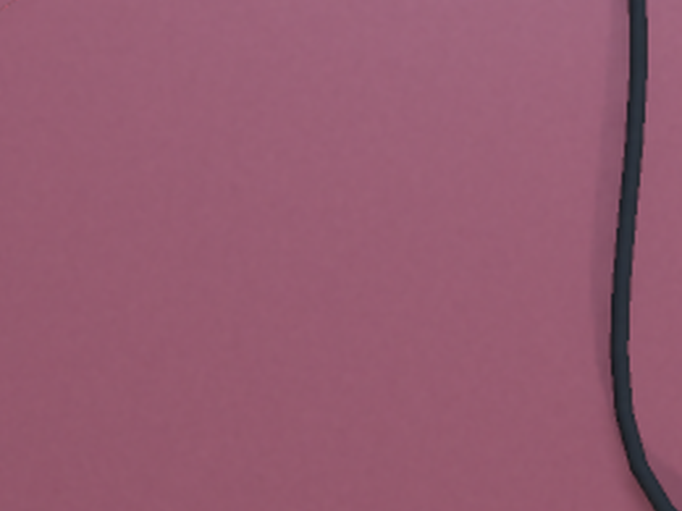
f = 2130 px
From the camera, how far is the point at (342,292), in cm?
I'd say 42.4 cm.
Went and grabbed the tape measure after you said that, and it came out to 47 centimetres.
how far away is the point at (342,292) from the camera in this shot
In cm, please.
47 cm, as you mentioned.
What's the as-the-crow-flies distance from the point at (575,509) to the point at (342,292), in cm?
I get 7 cm.
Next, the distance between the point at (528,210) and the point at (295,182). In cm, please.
5.2 cm
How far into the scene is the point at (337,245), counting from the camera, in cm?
47.1 cm.
